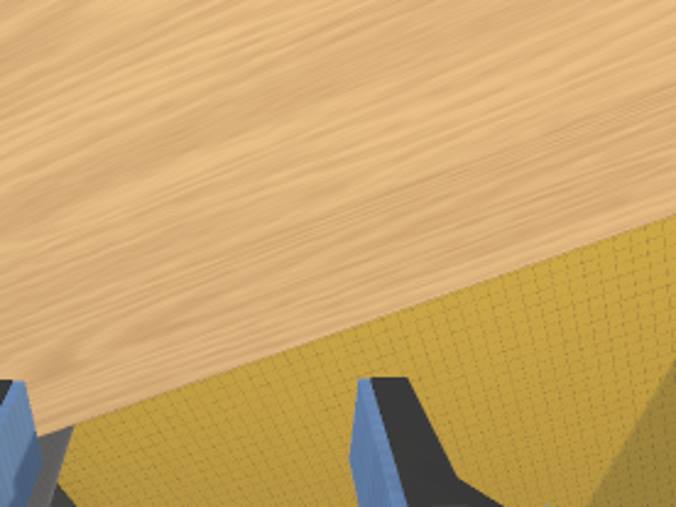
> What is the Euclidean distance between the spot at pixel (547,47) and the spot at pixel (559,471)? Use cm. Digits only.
163.4
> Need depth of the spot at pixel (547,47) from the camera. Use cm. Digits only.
24
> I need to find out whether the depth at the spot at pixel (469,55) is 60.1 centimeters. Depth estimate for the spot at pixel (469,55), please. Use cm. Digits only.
23.5
